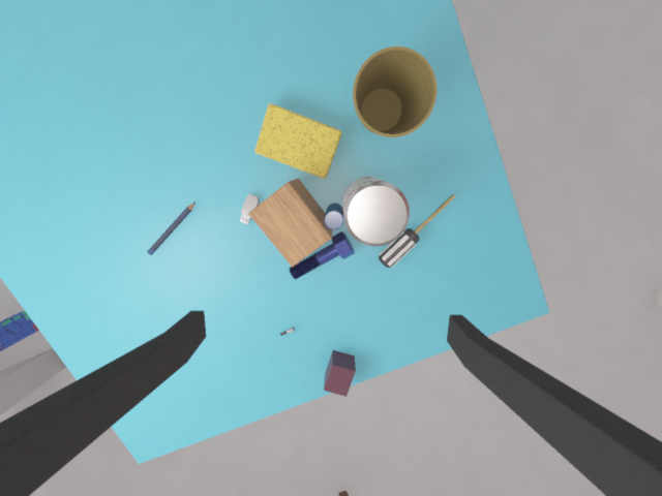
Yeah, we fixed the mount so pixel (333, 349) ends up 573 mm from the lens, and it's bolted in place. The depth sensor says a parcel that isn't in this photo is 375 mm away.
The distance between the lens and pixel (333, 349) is 573 mm.
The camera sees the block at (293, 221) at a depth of 412 mm.
